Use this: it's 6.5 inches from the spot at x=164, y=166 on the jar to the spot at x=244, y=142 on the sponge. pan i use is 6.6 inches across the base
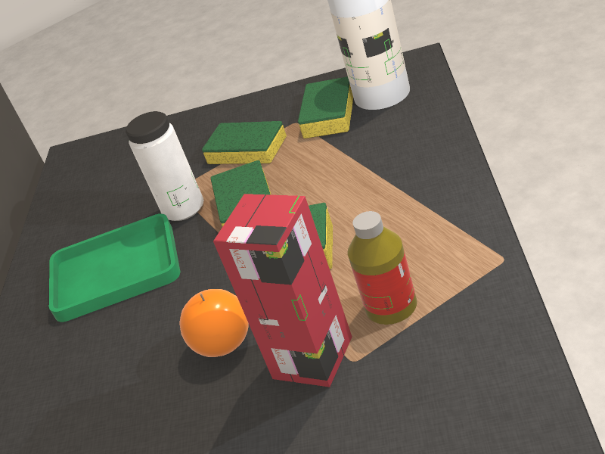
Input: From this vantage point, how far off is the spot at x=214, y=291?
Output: That's 38.5 inches.
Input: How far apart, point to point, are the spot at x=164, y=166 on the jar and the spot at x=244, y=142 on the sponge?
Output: 6.5 inches
